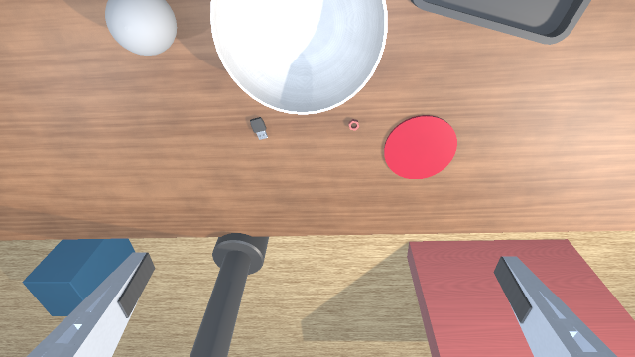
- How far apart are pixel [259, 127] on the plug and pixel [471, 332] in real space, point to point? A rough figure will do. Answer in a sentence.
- Measured in 3D, the distance from pixel [259, 127] on the plug to pixel [471, 332] is 139 centimeters.
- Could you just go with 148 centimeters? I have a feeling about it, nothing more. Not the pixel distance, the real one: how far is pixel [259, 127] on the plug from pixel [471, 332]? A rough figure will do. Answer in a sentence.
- A straight line from pixel [259, 127] on the plug to pixel [471, 332] would be 139 centimeters long.
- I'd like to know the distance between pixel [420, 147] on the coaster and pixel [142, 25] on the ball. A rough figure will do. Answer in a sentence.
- Pixel [420, 147] on the coaster and pixel [142, 25] on the ball are 36 centimeters apart.
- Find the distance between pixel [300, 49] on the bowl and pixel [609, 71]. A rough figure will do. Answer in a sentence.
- The Euclidean distance from pixel [300, 49] on the bowl to pixel [609, 71] measures 37 centimeters.
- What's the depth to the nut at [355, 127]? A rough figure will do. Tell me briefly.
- The scene depth at the nut at [355, 127] is 44 centimeters.
